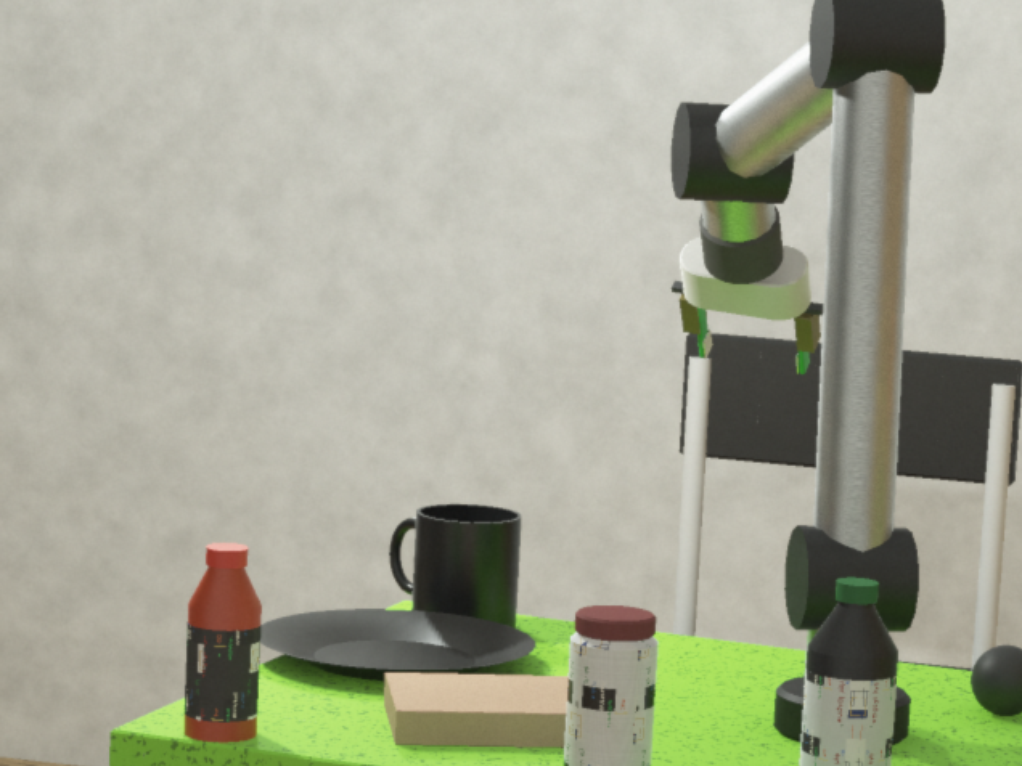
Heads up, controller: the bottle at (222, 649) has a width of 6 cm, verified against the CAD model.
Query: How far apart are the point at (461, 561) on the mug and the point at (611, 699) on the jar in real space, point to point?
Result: 59 cm
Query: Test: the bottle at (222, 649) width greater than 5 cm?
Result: yep
